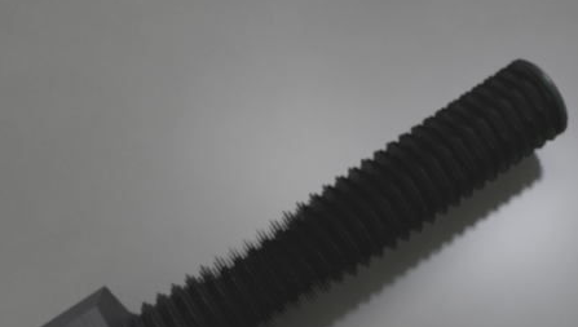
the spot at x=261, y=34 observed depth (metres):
0.152
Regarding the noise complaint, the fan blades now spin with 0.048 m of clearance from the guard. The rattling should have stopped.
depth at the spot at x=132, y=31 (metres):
0.156
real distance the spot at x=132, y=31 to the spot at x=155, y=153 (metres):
0.028
